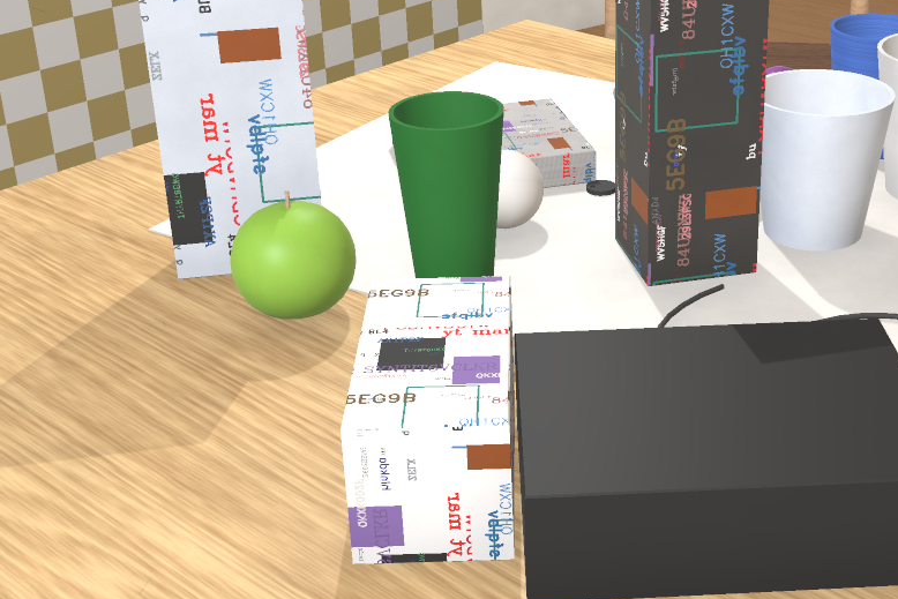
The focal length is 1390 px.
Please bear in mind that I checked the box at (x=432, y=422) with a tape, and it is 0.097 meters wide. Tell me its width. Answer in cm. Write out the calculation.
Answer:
Real span: about 9.7 cm (given)
So the width is 9.7 cm.
